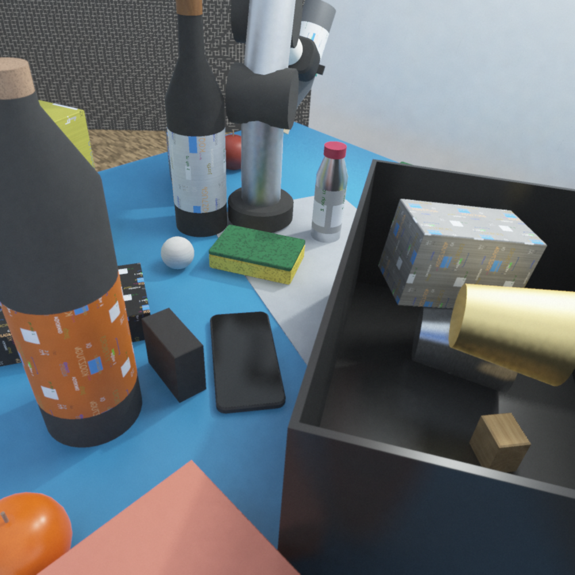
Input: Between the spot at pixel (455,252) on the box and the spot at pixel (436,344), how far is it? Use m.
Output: 0.096 meters
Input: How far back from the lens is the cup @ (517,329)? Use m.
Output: 0.406 meters
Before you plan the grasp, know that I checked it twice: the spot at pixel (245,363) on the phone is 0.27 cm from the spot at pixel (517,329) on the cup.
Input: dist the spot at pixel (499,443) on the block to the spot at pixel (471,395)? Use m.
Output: 0.098 meters
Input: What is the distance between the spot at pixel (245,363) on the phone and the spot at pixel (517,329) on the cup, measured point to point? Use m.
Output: About 0.265 meters, going by the photo. Is 0.27 cm a typo?
